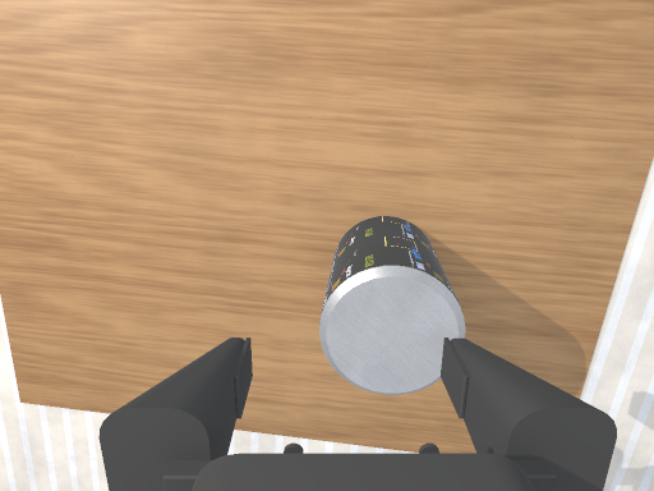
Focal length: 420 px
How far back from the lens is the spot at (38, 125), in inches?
About 12.2 inches.
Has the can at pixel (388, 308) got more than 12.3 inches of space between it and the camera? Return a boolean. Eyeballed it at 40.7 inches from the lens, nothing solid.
false
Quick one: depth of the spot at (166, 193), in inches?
Estimated at 12.4 inches.
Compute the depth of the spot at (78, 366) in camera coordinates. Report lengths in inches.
14.6 inches, roughly.
